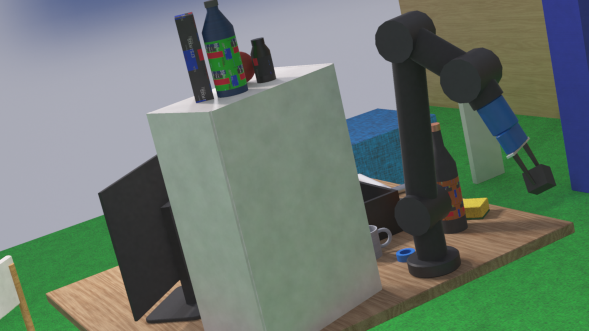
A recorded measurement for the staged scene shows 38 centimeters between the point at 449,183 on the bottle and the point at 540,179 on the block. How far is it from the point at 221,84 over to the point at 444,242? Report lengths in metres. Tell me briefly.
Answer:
I get 0.57 m.
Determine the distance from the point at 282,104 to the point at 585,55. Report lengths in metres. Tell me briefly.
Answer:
2.69 m
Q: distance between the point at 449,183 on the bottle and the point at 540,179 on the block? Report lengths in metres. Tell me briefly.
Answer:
Straight line: 0.38 m.
